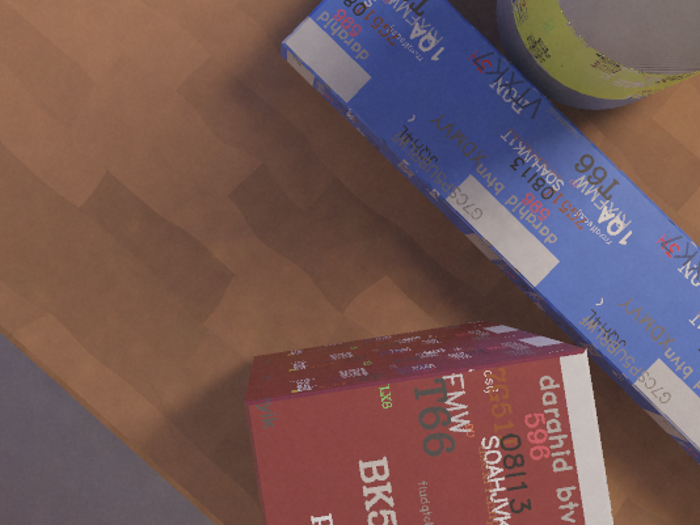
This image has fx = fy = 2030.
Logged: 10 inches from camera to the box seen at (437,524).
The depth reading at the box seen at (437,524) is 10 inches.
